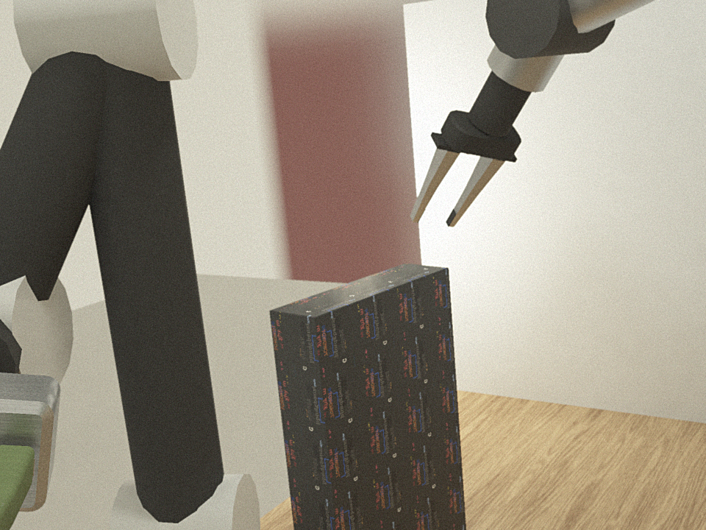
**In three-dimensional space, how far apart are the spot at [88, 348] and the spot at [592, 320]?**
4336 millimeters

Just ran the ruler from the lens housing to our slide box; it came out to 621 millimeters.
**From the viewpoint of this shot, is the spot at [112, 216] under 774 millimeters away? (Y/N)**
Y

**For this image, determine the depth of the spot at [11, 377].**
422 millimeters

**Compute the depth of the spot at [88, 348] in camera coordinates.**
5083 millimeters

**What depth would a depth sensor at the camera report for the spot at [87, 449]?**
3603 millimeters

